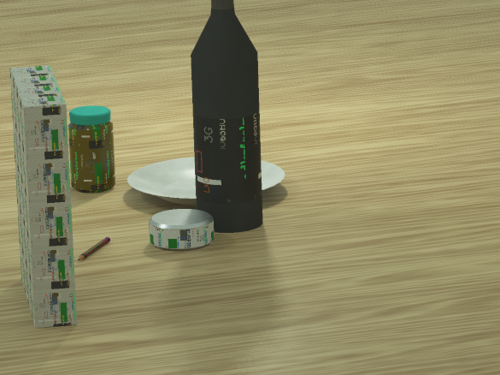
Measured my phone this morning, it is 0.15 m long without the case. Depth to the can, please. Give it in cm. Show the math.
Real size ~ 8.3 cm
Opposite edges: (149, 229), (213, 229)
Size in the image = 213 - 149 = 64 px
Focal length ~ 2990 px
Distance from the camera = focal length * real size / size in the image = 2990 * 8.3 / 64 = 387.8 cm
